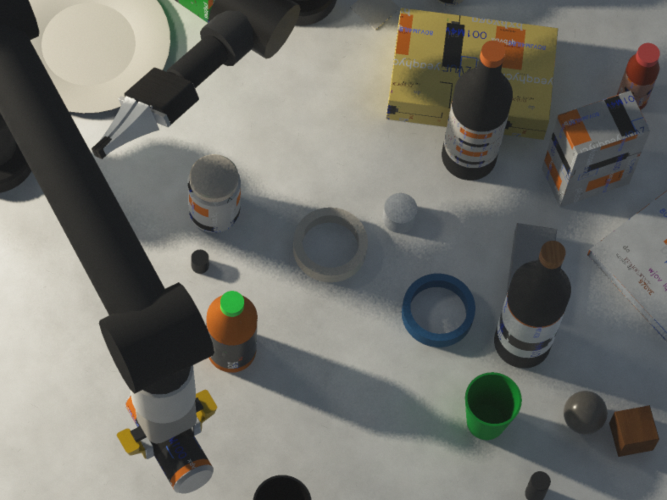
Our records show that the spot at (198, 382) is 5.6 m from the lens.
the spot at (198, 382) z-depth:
5.6 m
